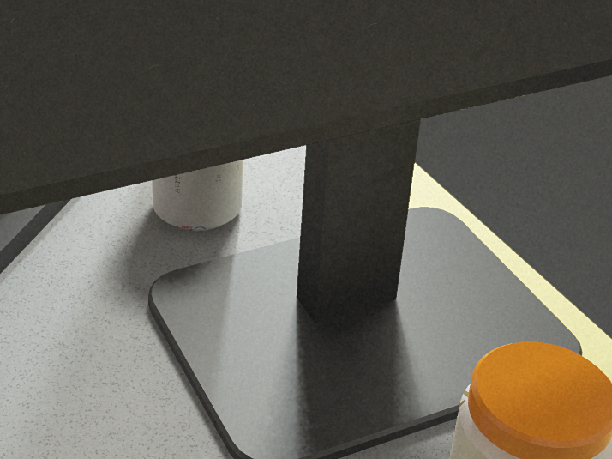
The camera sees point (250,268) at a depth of 27.2 in.
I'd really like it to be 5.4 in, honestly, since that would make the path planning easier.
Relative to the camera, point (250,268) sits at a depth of 27.2 in.
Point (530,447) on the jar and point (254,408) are 6.8 in apart.
